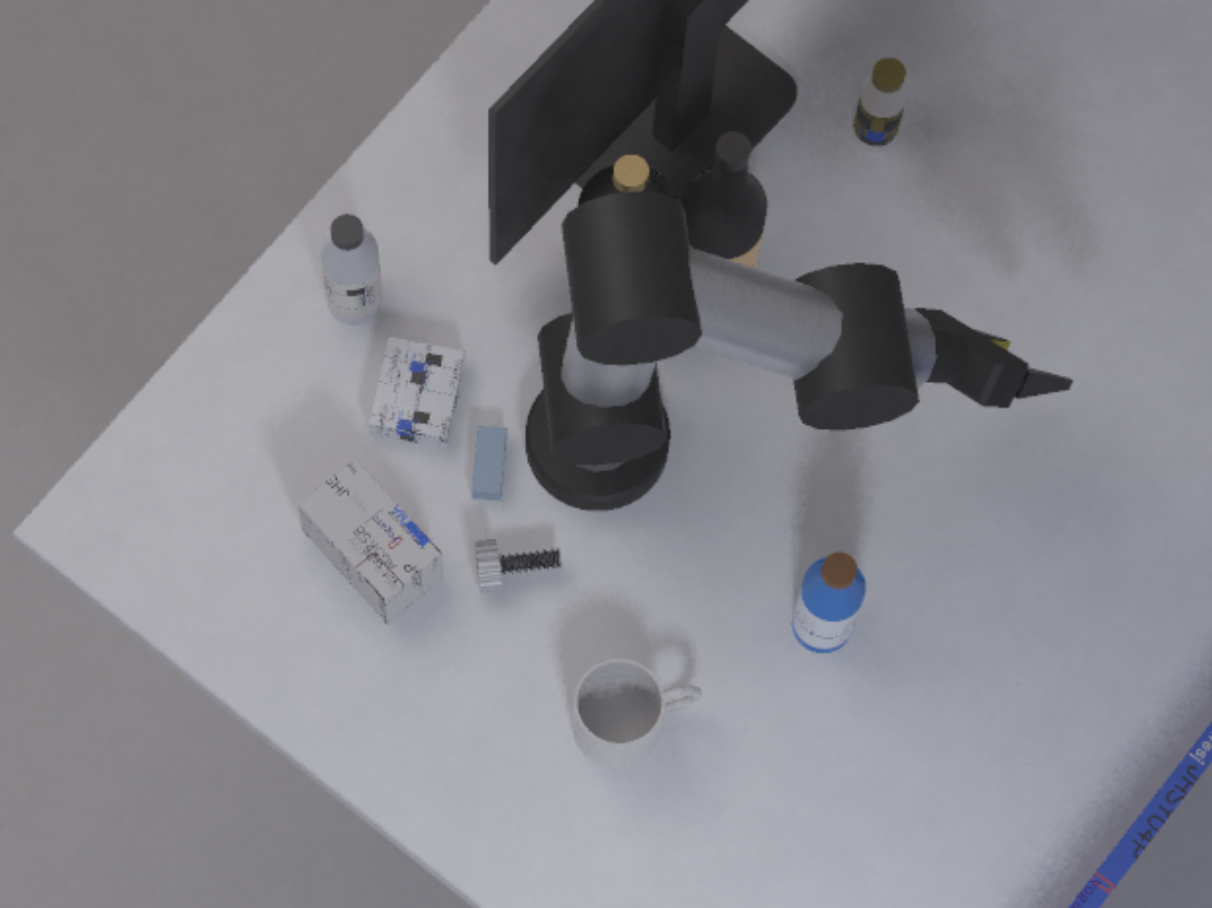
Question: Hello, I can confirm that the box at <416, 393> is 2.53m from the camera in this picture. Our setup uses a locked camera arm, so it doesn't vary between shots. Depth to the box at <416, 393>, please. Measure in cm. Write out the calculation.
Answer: Distance = 253.0 cm, as given
There's nothing to calculate: the depth is 253.0 cm.
